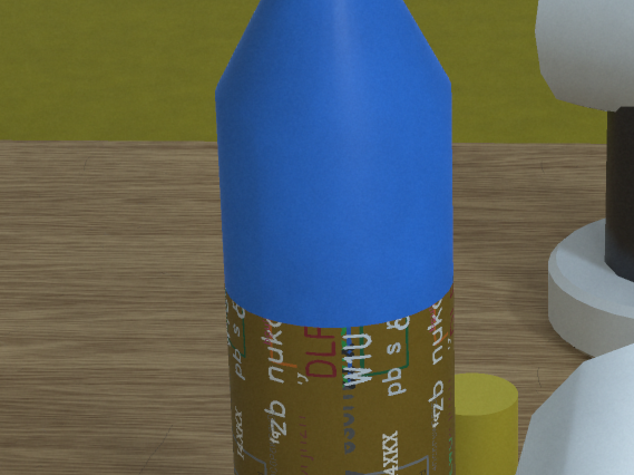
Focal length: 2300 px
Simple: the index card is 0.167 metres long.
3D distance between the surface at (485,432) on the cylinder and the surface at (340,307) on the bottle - 0.209 metres.
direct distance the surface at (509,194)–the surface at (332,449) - 0.52 metres.
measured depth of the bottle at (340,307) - 0.84 metres.
